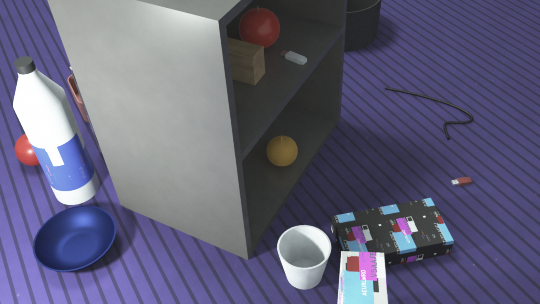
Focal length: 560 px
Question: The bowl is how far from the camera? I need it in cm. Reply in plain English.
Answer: Estimated at 103.2 cm.

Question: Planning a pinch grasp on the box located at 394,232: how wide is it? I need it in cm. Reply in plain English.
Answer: The box located at 394,232: about 10.7 cm.

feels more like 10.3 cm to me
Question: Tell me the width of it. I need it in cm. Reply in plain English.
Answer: Somewhere near 10.7 cm.

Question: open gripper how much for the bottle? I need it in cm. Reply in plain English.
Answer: About 8.6 cm across.

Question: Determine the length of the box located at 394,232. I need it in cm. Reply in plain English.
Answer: I'd say 19.3 cm.

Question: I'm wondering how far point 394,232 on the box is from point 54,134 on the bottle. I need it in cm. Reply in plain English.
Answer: It comes to 61.9 cm.

